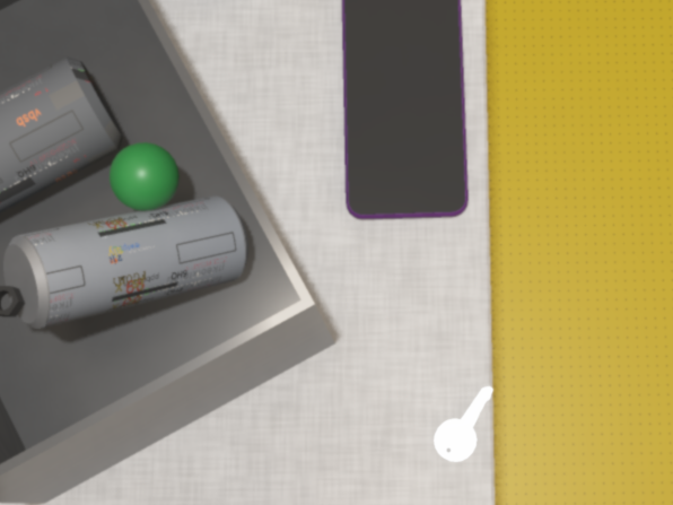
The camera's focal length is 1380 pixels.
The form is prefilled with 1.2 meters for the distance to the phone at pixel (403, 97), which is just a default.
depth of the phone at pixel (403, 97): 0.874 meters
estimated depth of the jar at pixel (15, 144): 0.824 meters
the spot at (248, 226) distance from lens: 0.87 meters
